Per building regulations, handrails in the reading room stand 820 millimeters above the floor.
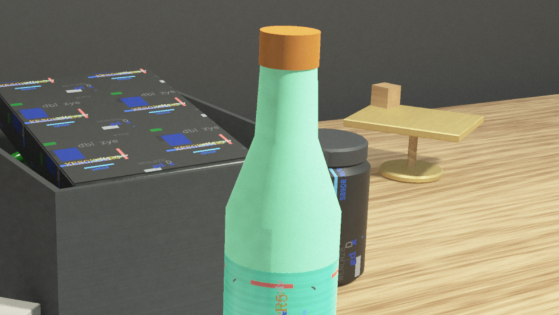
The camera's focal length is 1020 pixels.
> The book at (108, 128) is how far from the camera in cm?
73.7cm
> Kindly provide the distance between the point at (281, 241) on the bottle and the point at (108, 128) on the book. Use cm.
27.3cm
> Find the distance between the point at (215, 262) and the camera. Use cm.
67.9cm
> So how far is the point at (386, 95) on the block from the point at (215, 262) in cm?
47.4cm
